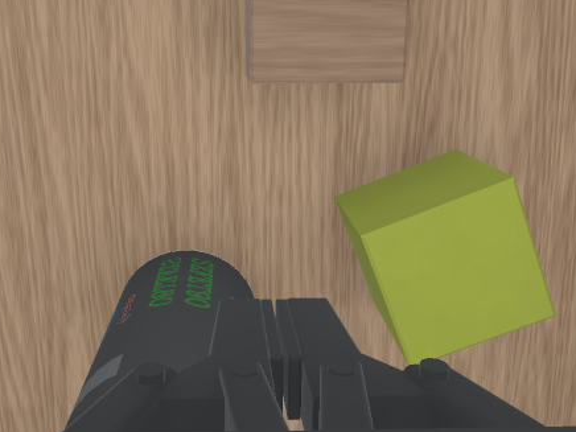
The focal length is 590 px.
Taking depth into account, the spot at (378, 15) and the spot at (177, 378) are 15 centimeters apart.
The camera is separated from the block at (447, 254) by 22.7 centimeters.
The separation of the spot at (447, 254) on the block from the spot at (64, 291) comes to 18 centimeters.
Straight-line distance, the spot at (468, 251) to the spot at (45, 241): 19 centimeters.
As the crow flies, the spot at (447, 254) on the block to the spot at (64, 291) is 18 centimeters.
